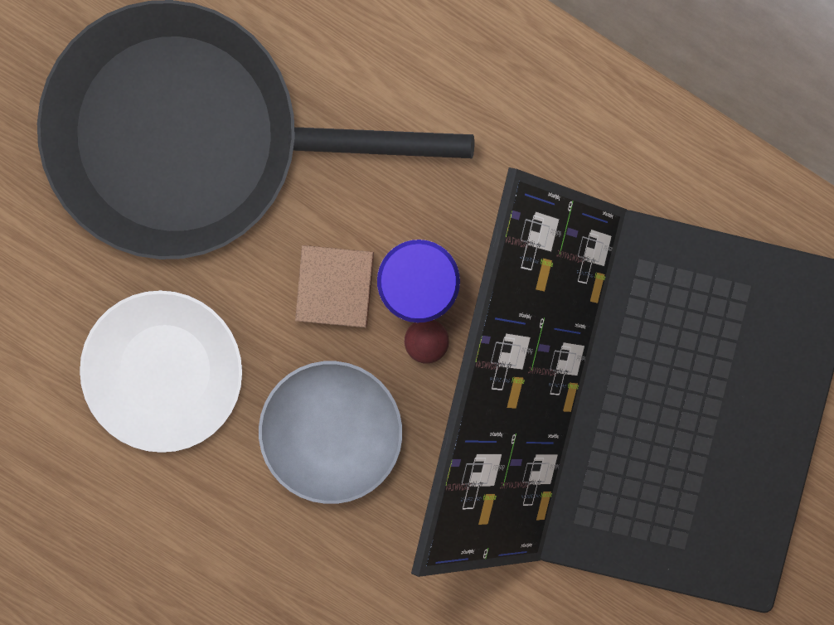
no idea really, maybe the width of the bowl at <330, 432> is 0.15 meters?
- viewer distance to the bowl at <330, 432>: 1.3 meters
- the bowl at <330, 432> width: 0.14 meters
